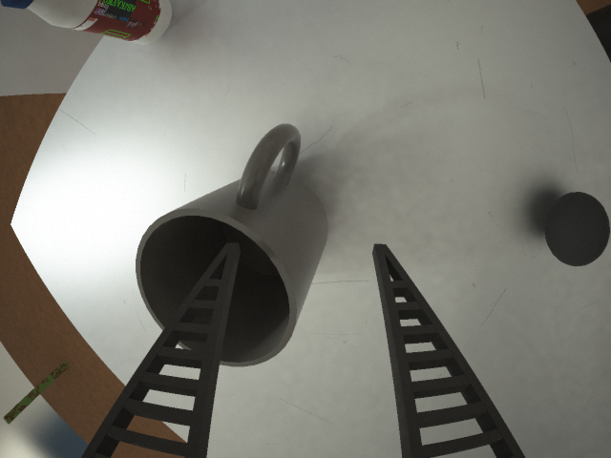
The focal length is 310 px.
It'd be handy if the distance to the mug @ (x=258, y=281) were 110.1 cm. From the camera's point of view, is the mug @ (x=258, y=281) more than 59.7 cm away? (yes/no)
No.
